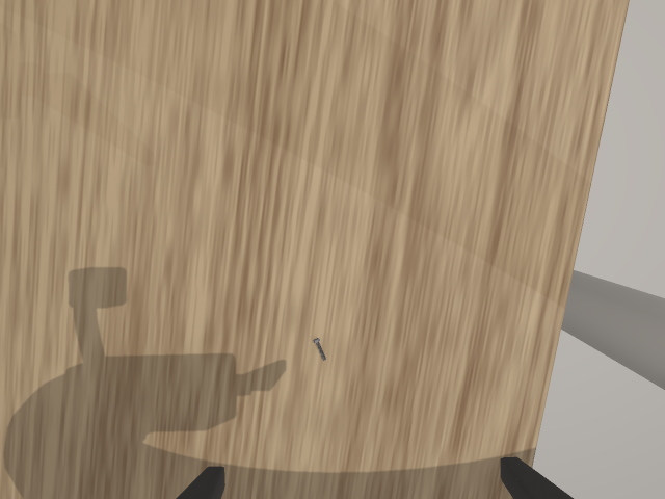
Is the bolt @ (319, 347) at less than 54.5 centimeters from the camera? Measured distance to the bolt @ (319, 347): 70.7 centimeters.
nope
